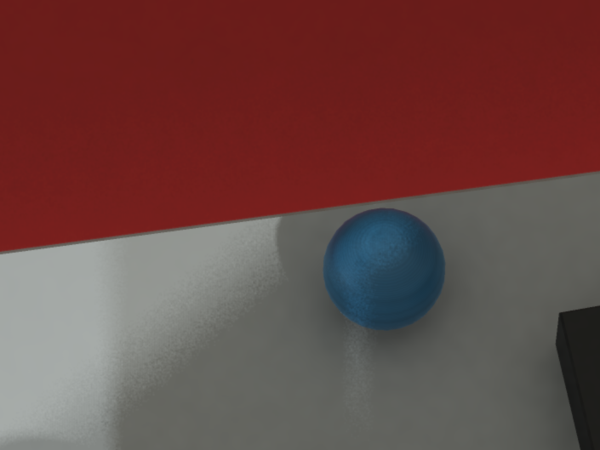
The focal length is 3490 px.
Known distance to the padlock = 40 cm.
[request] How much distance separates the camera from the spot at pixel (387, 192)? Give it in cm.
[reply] about 186 cm
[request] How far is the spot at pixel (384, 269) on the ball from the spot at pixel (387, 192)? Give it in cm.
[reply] about 75 cm
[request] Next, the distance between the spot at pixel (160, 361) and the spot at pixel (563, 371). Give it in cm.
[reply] about 13 cm
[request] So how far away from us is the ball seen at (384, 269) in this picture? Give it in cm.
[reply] about 111 cm
